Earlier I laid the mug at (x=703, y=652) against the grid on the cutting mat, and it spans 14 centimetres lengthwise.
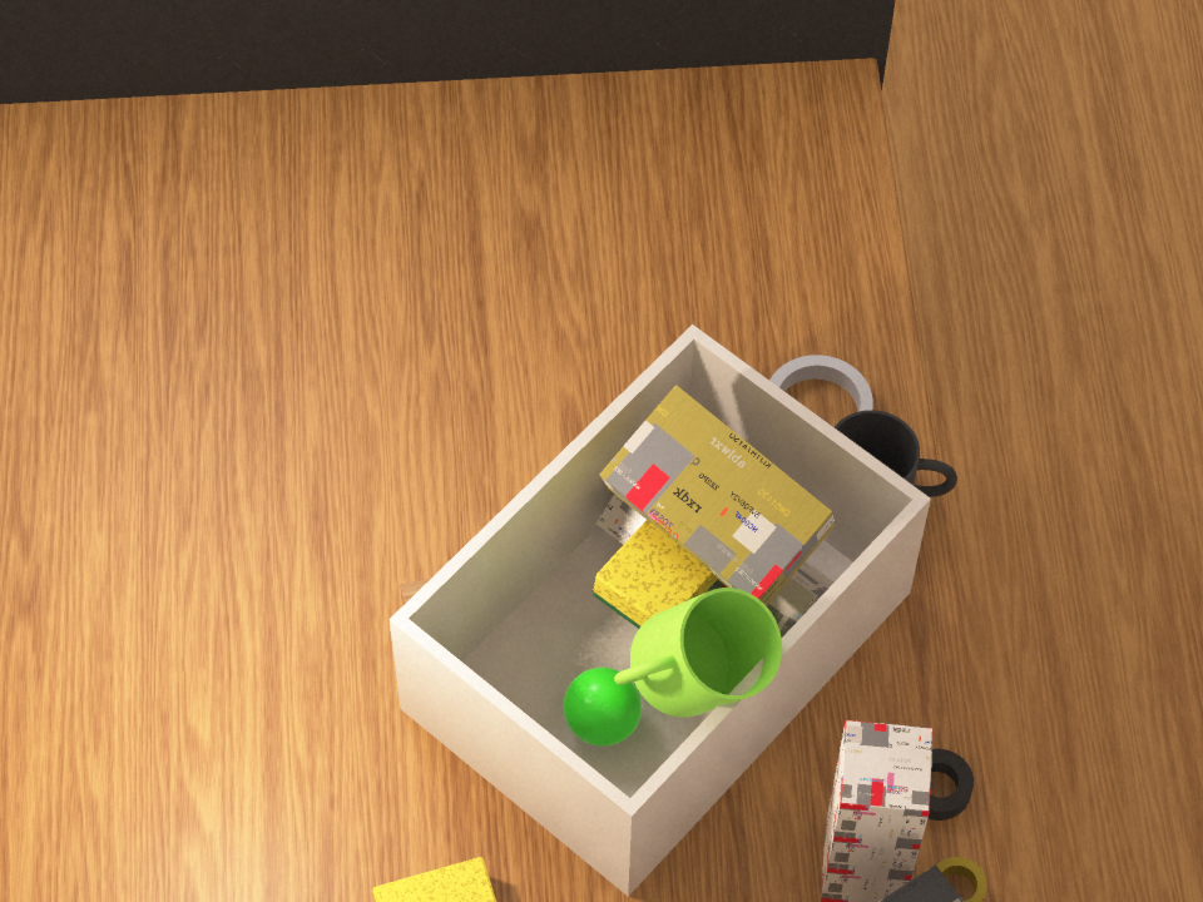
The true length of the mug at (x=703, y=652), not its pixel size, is 14 centimetres.
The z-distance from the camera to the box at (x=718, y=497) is 262 centimetres.
